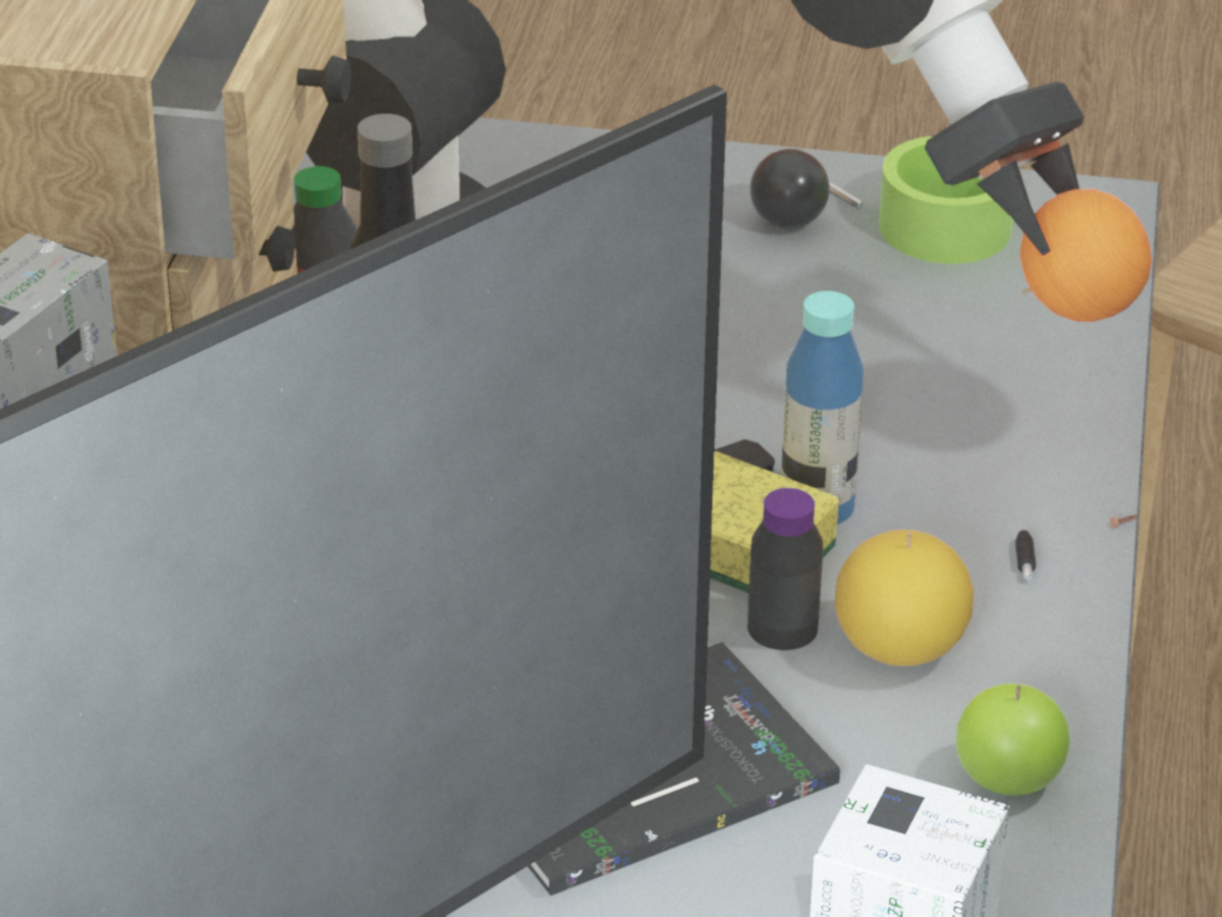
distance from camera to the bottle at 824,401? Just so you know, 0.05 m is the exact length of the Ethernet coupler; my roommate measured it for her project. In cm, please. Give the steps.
True span ≈ 4.6 cm
Edge pixels: (784, 405), (860, 409)
Span in the image = √((860 - 784)² + (409 - 405)²) = 76 px
Focal length ≈ 3180 px
Depth = focal length × true span / span in the image = 3180 × 4.6 / 76 = 192.5 cm
